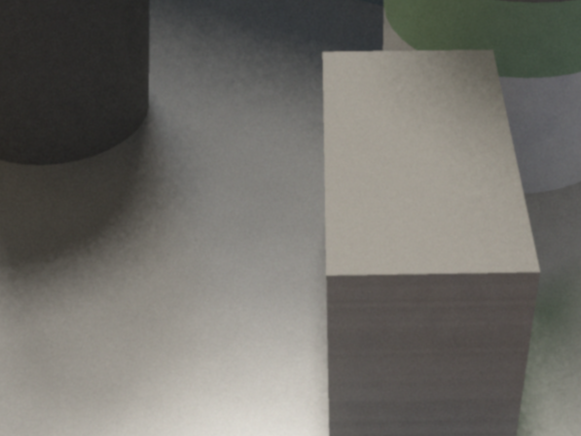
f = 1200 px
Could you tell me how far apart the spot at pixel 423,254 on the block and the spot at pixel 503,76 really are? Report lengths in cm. approximately 9.6 cm
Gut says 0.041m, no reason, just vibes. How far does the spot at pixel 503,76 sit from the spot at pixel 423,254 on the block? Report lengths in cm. approximately 9.6 cm
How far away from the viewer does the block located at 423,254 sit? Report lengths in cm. approximately 24.5 cm
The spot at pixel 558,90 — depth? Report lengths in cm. approximately 32.6 cm
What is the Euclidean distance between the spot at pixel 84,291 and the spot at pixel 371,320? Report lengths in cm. approximately 10.2 cm
